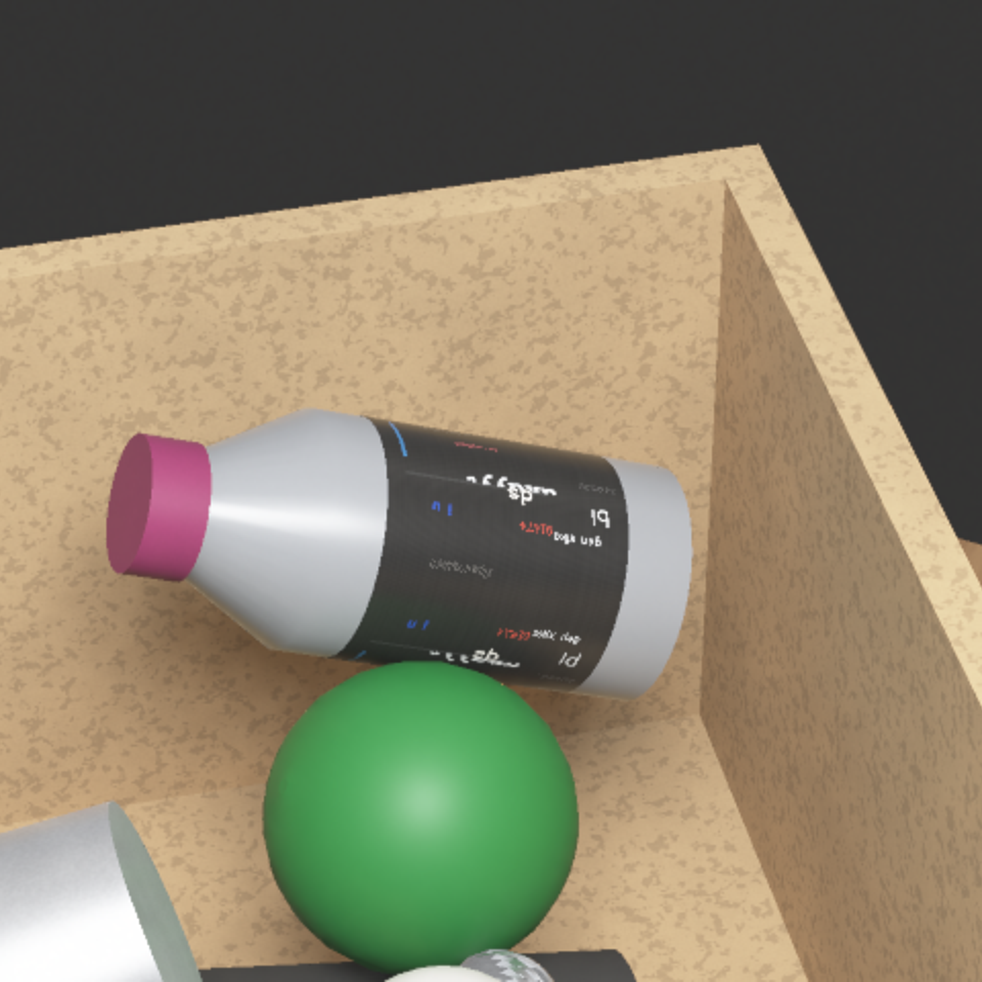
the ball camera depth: 83 cm
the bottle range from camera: 86 cm
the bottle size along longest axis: 13 cm
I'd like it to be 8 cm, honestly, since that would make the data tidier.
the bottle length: 13 cm
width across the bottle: 5 cm
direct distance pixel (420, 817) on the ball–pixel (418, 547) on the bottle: 6 cm
